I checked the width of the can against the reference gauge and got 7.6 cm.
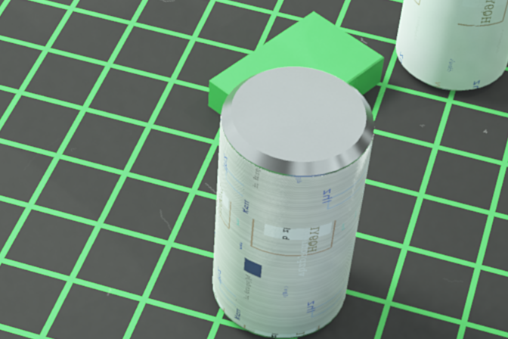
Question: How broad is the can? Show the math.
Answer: True span ≈ 7.6 cm (from the question)
Answer: 7.6 cm
